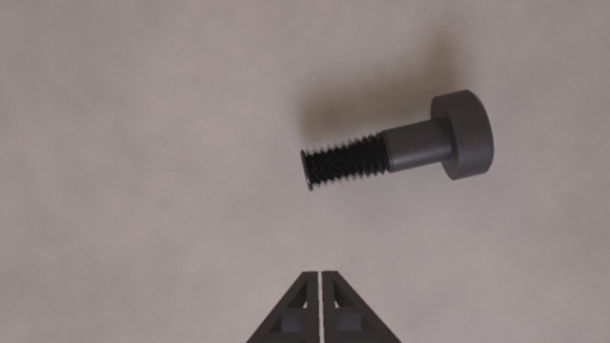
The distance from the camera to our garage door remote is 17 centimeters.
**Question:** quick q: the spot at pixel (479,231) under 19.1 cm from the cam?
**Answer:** No

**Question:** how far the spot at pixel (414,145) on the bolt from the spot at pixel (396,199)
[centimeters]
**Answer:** Around 4.3 cm

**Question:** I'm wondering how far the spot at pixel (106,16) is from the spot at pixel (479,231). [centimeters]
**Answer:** Around 20.6 cm

